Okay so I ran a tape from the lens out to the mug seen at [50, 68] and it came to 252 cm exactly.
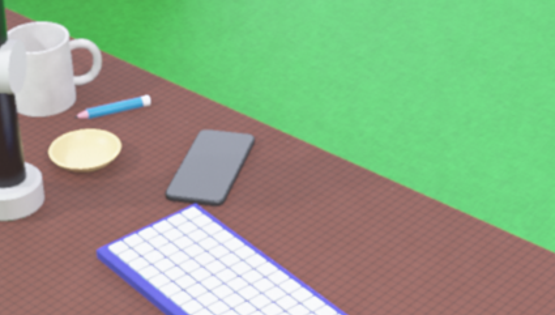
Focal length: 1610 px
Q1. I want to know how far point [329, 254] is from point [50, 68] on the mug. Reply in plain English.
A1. Straight line: 59 cm.

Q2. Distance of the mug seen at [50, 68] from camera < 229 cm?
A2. no

